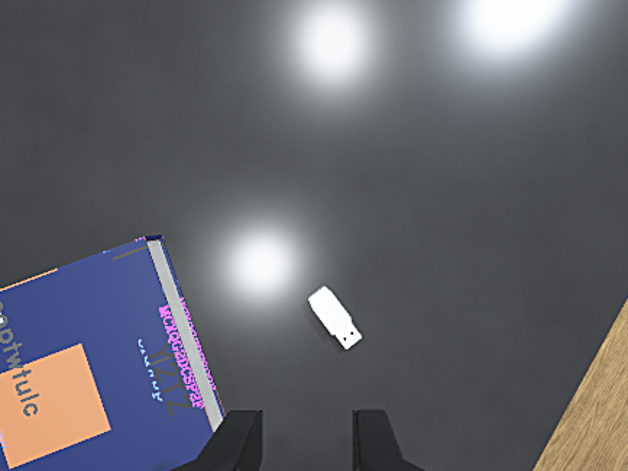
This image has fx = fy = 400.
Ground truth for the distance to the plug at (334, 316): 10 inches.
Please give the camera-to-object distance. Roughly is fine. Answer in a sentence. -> The plug at (334, 316) has a depth from the camera of 10 inches.
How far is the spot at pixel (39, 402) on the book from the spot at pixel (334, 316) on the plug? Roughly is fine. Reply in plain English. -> Straight-line distance, the spot at pixel (39, 402) on the book to the spot at pixel (334, 316) on the plug: 7 inches.
